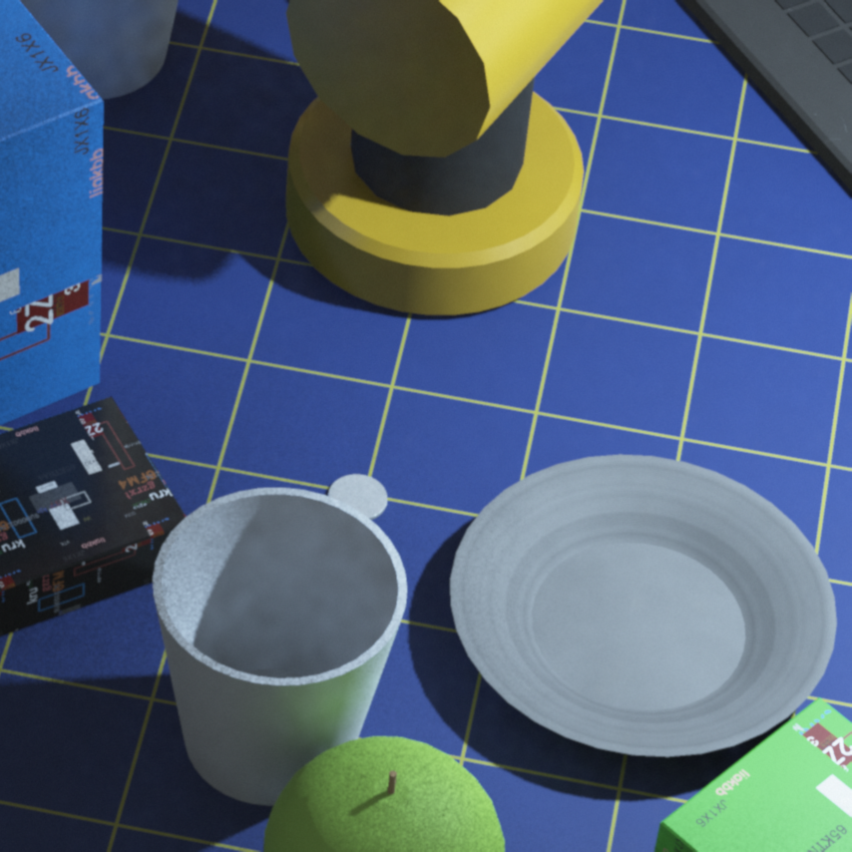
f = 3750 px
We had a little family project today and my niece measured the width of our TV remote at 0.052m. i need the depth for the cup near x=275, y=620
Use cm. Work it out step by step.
Physical size ≈ 8.2 cm
Opposite edges: (168, 666), (402, 617)
Size in the image = √((402 - 168)² + (666 - 617)²) = 239 px
Distance from the camera = focal length × physical size / size in the image = 3750 × 8.2 / 239 = 128.7 cm
